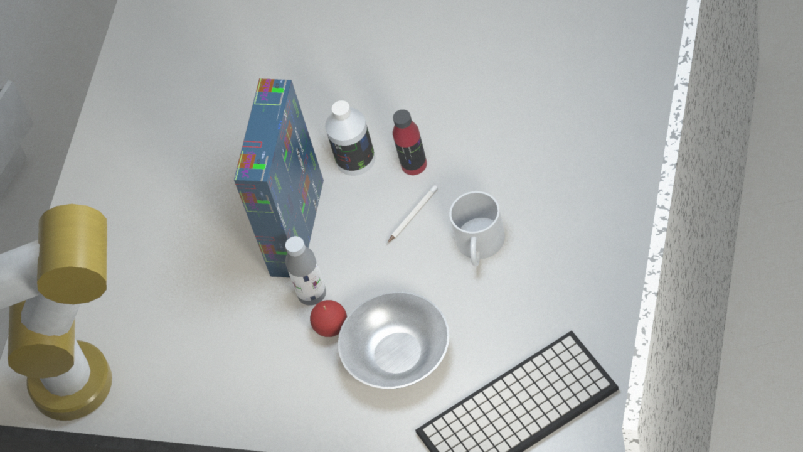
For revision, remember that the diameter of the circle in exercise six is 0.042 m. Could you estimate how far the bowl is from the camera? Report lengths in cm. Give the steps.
Actual size ~ 17.8 cm
Edge pixels: (338, 340), (448, 340)
Size in the image = 448 - 338 = 110 px
Focal length ~ 2210 px
Distance from the camera = focal length * actual size / size in the image = 2210 * 17.8 / 110 = 357.6 cm
